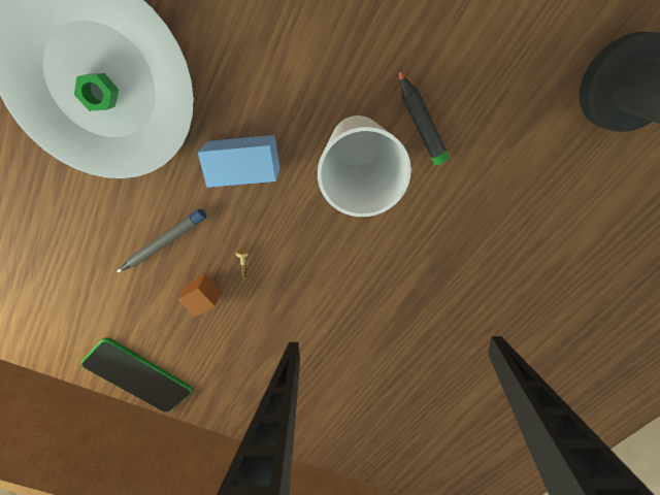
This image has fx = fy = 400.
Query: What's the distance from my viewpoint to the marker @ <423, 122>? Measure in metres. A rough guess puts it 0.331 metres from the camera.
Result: About 0.405 metres
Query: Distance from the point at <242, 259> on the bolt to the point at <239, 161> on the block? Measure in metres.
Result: About 0.138 metres
